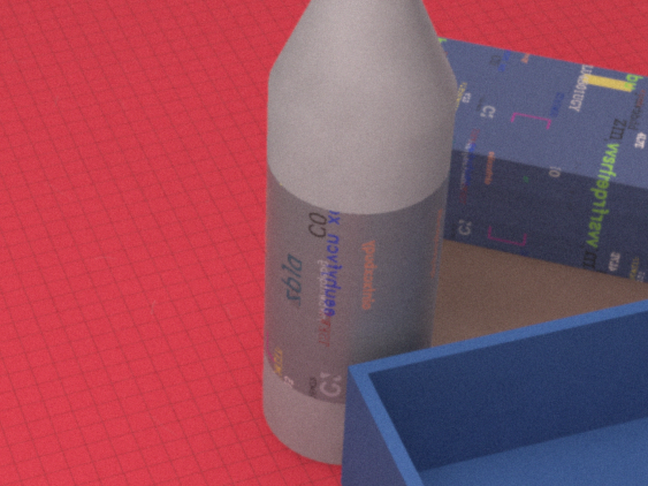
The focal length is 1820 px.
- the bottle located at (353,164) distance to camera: 71.2 centimeters.
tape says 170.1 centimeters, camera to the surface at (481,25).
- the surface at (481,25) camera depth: 170.1 centimeters.
